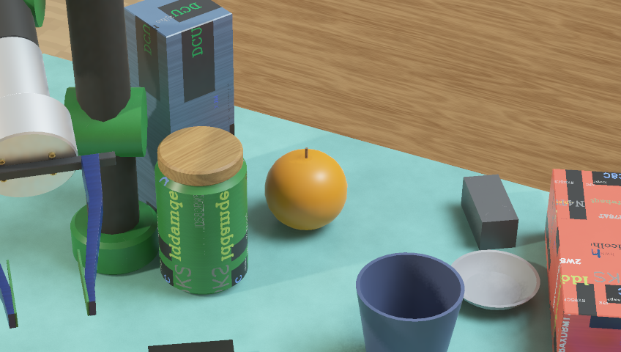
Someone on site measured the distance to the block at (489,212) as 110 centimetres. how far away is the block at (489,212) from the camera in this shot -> 110 centimetres
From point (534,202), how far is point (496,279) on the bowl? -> Approximately 10.8 centimetres
